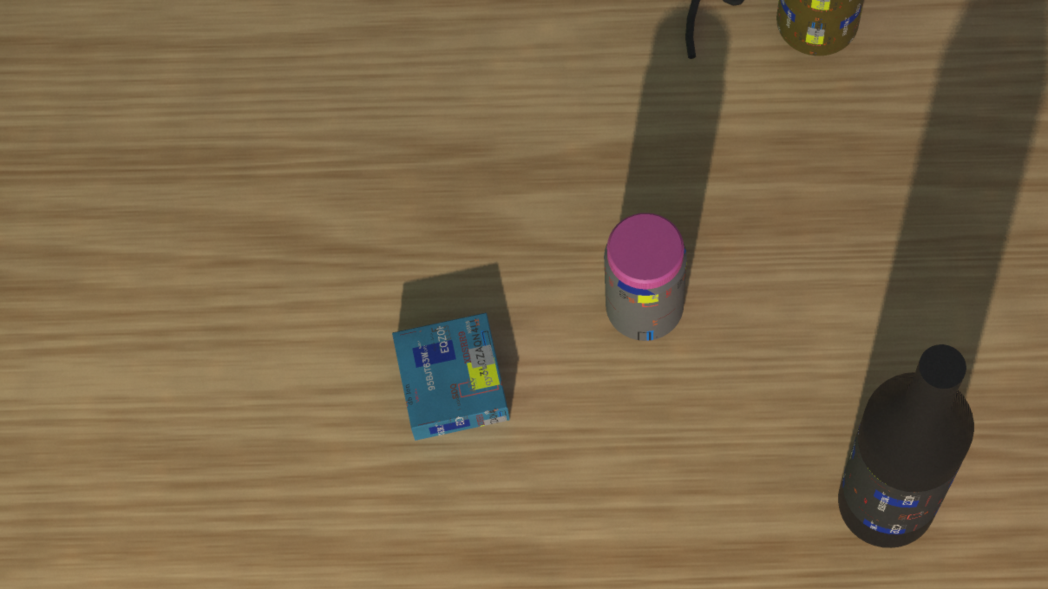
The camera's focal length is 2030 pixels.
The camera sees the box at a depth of 158 centimeters.
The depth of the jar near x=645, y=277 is 151 centimeters.
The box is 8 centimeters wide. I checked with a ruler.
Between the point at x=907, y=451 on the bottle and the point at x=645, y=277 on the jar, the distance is 27 centimeters.
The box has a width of 8 centimeters.
